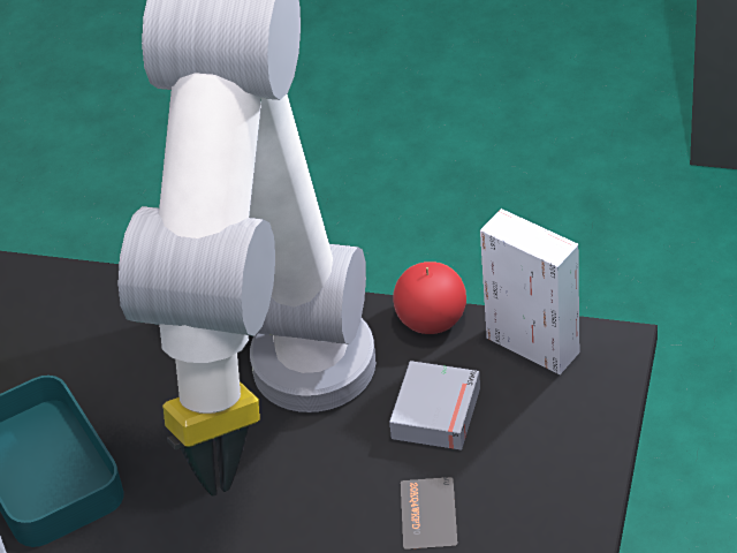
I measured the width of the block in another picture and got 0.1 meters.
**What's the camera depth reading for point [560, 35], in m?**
3.6

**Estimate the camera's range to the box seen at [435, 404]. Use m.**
2.1

